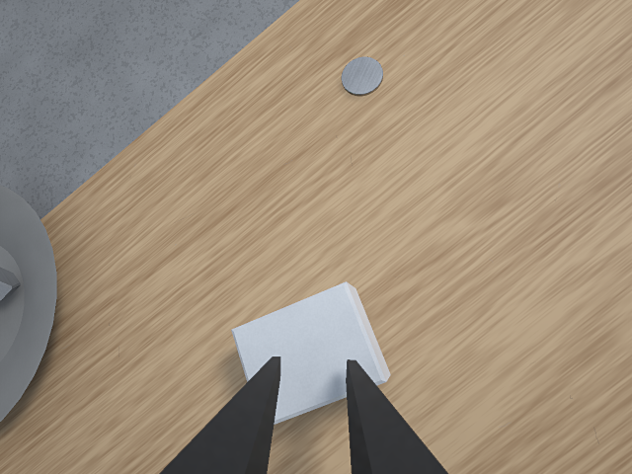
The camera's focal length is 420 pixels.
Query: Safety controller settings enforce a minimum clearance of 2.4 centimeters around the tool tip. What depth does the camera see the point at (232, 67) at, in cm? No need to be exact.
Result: 24 centimeters
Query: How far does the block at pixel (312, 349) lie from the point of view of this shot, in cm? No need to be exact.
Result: 16 centimeters
